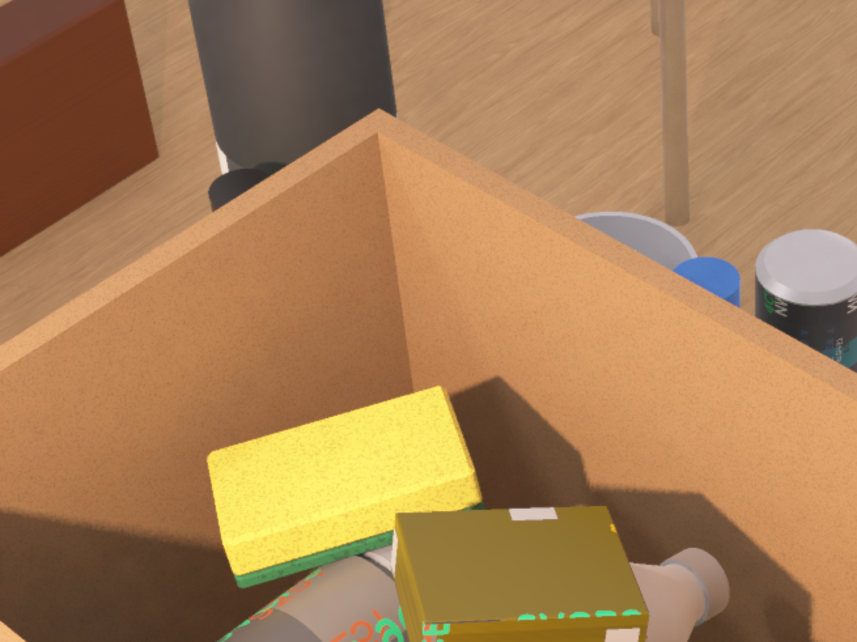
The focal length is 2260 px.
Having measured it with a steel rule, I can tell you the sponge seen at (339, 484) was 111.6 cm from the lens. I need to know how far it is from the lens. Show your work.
Depth = 111.6 cm (as stated)
So the depth is 111.6 cm.
